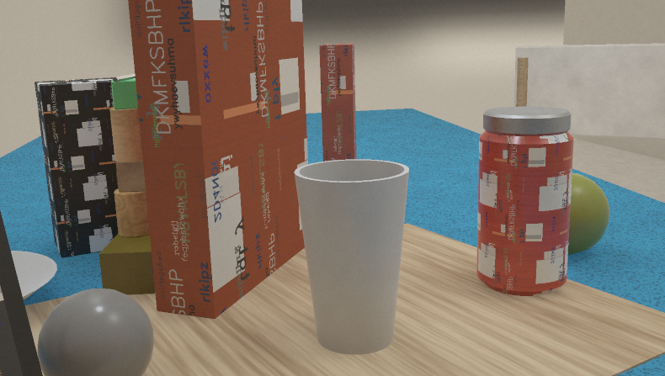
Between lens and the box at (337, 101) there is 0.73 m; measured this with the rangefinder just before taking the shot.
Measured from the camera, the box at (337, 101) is 0.73 m away.
